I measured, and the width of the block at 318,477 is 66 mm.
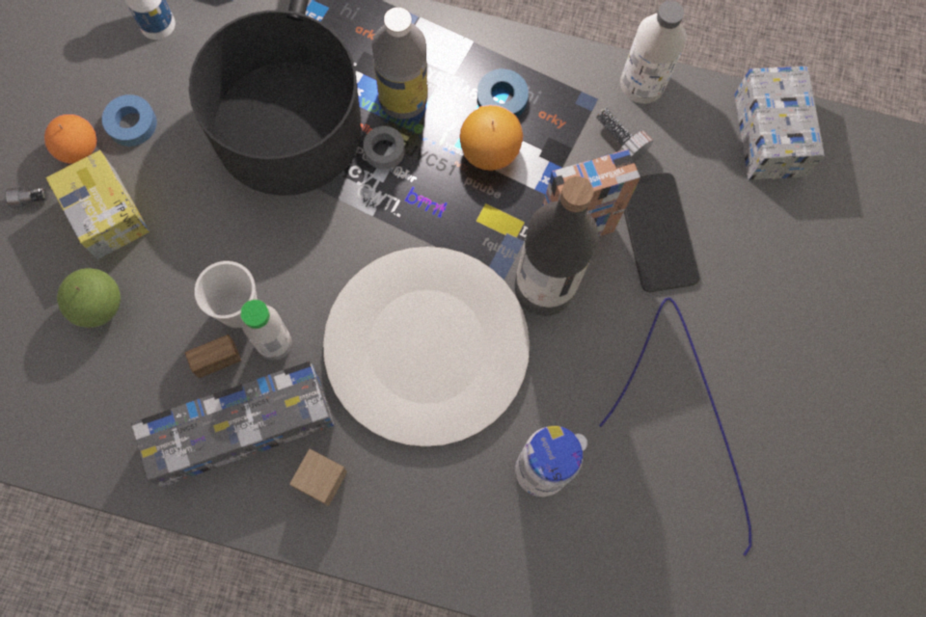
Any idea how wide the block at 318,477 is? 66 mm
